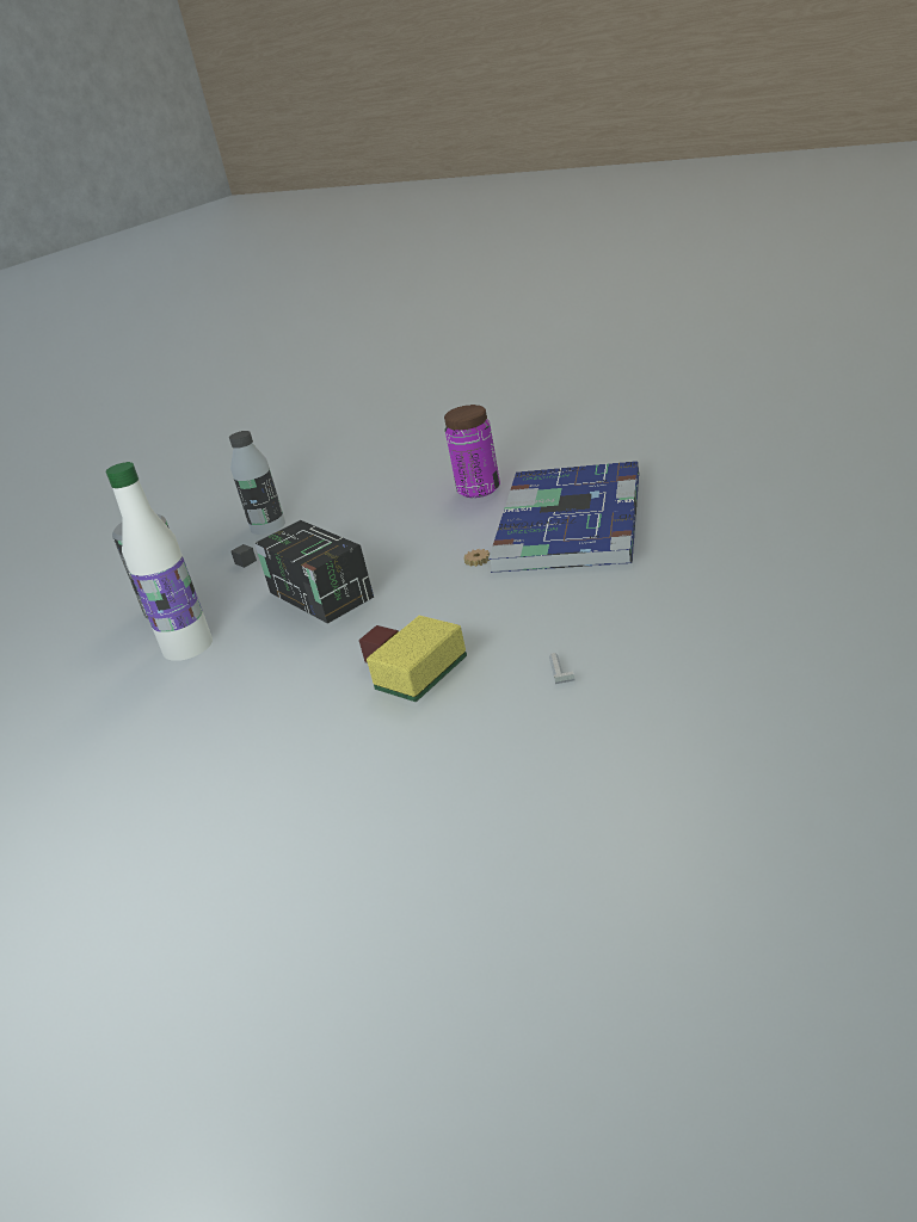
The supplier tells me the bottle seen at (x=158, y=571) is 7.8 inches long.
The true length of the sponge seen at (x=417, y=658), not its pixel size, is 3.4 inches.
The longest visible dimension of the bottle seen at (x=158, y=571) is 7.8 inches.
